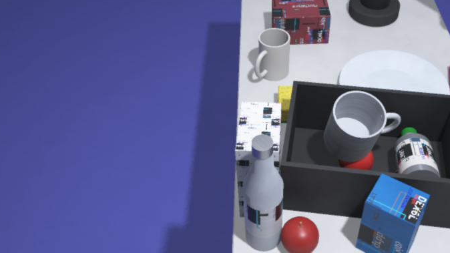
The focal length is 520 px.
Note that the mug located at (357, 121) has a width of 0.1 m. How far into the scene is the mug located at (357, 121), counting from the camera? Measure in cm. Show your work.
Physical size ≈ 10.0 cm (from the question)
Edges: (329, 150), (378, 101)
Apparent size = √((378 − 329)² + (150 − 101)²) = 69 px
Distance = focal length × physical size ÷ apparent size = 520 × 10.0 ÷ 69 = 75.4 cm
